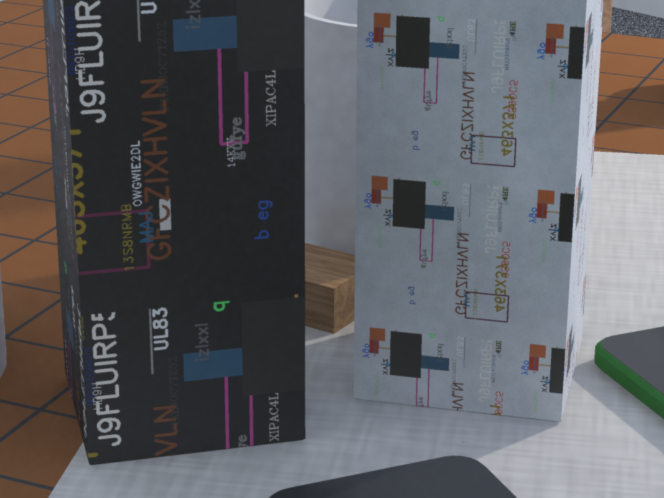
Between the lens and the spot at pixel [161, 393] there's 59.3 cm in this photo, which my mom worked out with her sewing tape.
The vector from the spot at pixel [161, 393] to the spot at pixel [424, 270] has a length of 10.5 cm.
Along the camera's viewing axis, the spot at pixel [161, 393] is 59.3 cm out.
